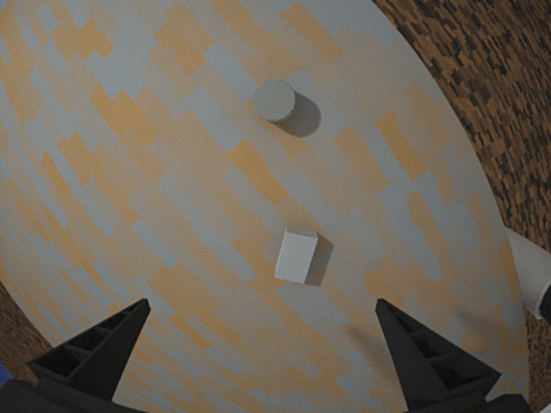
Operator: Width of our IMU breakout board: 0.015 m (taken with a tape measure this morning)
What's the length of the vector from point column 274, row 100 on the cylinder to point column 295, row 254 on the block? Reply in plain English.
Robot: About 0.121 m, straight-line.
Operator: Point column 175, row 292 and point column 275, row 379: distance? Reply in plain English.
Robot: About 0.167 m, straight-line.
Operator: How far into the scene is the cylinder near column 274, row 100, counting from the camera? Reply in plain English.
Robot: Looks like 0.178 m.
